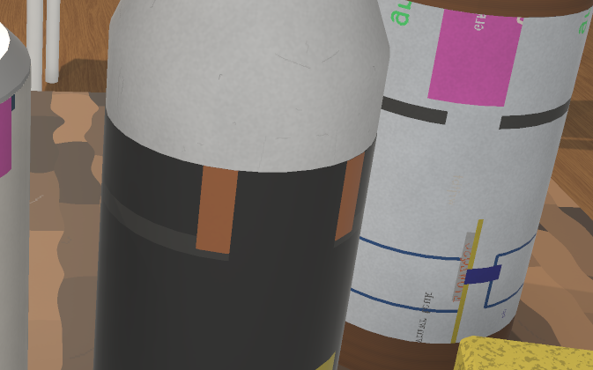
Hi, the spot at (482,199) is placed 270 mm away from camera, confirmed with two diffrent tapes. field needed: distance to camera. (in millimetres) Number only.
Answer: 270
